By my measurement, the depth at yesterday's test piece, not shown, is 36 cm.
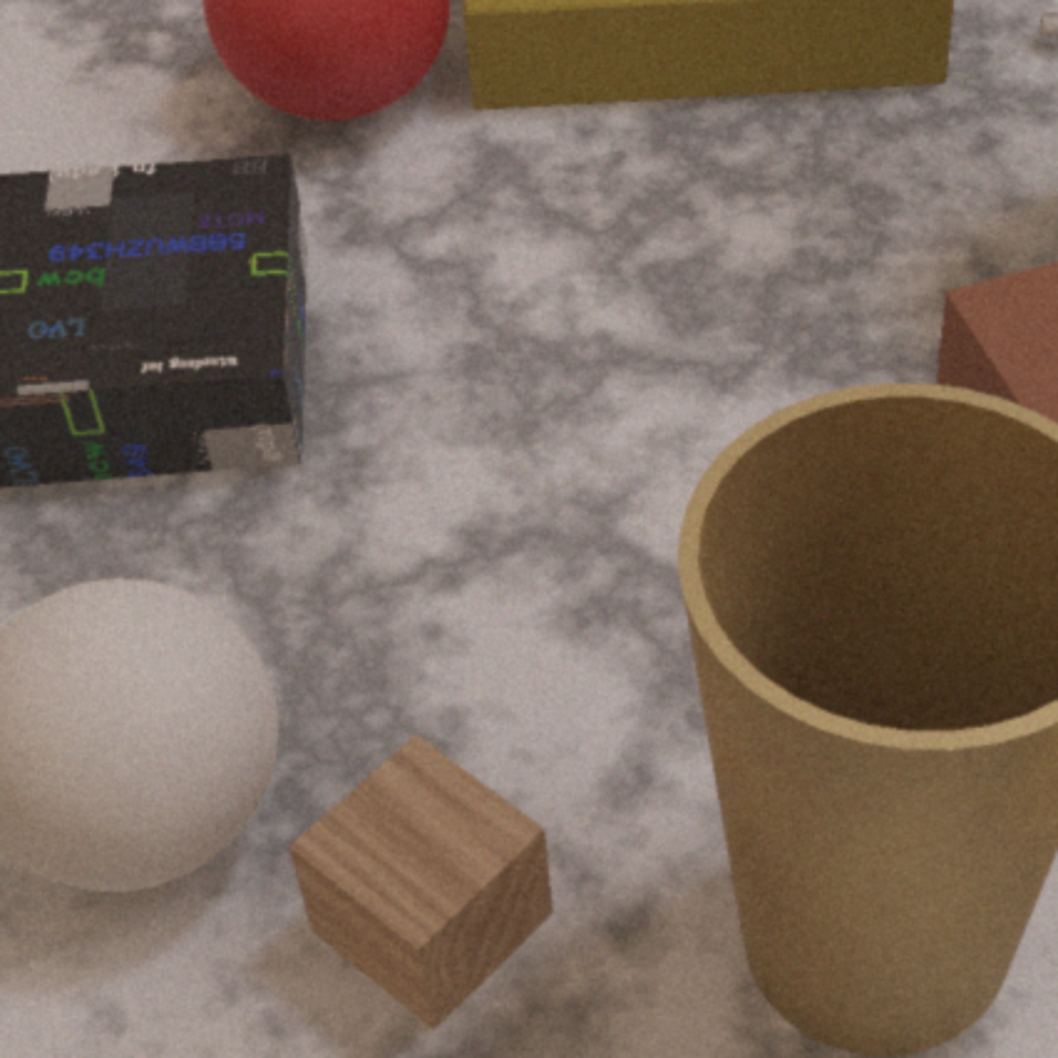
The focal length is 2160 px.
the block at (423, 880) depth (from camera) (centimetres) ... 38
